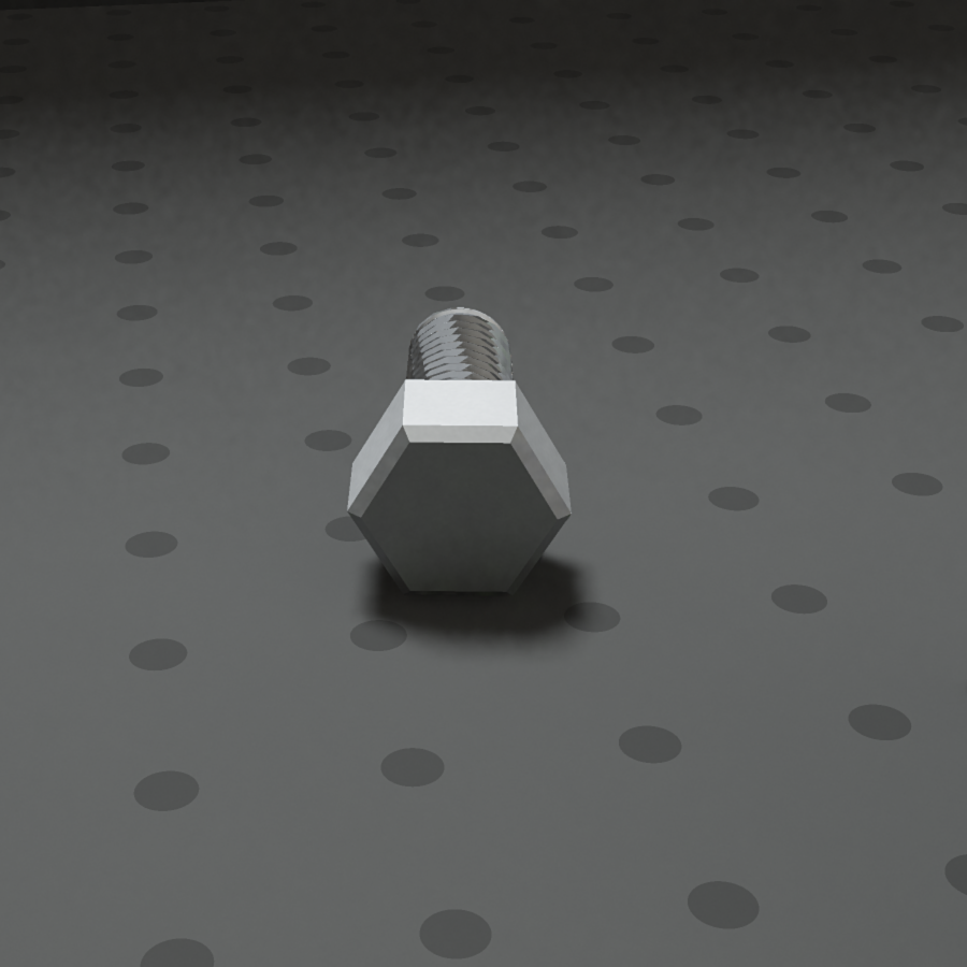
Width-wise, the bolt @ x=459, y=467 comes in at 2.8 cm.
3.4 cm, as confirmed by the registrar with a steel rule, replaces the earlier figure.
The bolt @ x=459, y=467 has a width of 3.4 cm.
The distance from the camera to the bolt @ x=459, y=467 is 28.2 cm.
